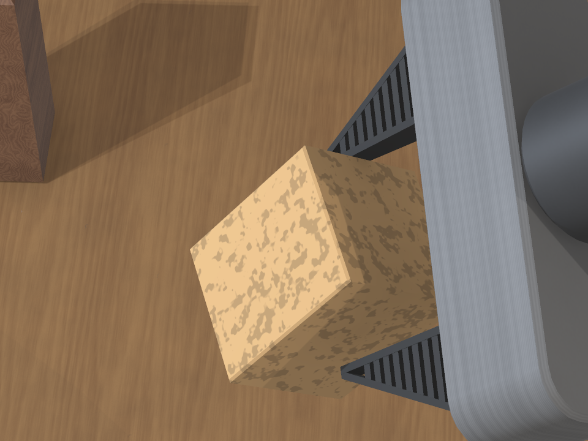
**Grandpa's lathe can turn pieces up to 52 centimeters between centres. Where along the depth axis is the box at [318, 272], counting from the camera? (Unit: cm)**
About 74.9 centimeters.

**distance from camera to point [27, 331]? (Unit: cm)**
Close to 191.1 centimeters.

